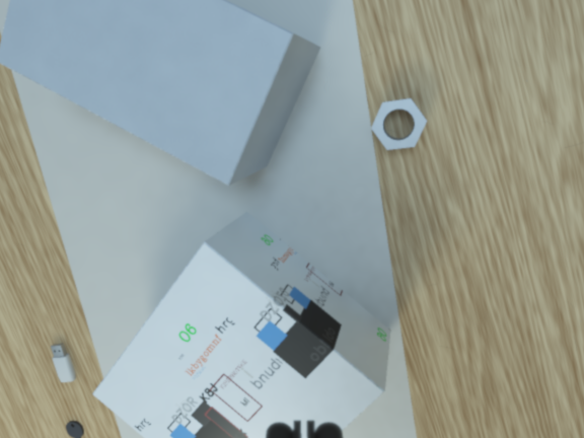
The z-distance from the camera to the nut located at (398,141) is 330 millimetres.
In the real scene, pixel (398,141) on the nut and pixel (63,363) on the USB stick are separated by 376 millimetres, point to point.
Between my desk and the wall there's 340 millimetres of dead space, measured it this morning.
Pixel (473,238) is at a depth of 350 millimetres.
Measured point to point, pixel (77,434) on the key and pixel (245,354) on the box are 285 millimetres apart.
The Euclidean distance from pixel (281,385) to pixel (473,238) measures 173 millimetres.
